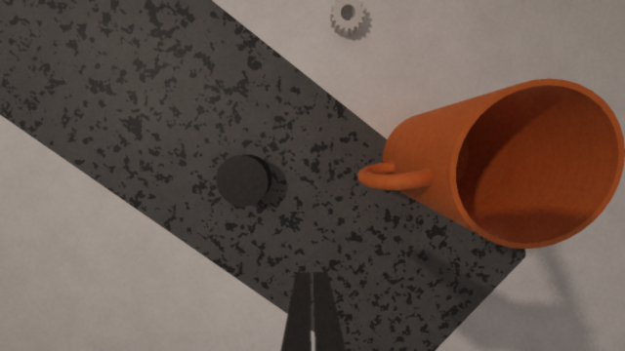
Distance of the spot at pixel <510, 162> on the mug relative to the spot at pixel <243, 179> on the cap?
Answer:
That's roughly 0.223 meters.
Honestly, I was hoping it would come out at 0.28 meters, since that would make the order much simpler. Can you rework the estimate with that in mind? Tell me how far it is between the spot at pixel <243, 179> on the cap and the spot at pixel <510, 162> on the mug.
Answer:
It comes to 0.223 meters.
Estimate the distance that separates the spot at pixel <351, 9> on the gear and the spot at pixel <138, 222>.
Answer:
Roughly 0.304 meters.
